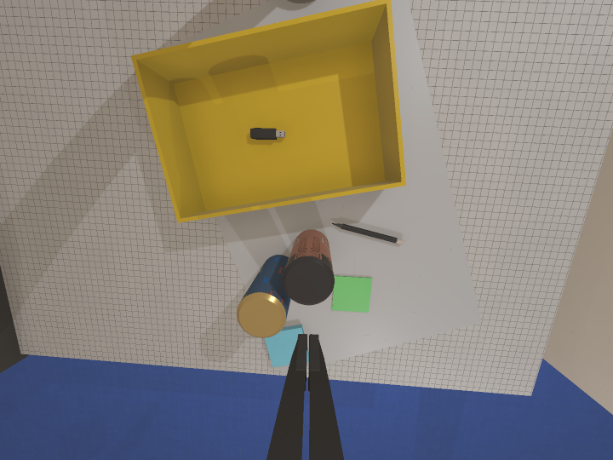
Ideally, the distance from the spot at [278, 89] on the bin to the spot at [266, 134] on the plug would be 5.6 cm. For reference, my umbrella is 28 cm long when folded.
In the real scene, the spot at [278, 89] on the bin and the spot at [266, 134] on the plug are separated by 6.2 cm, point to point.
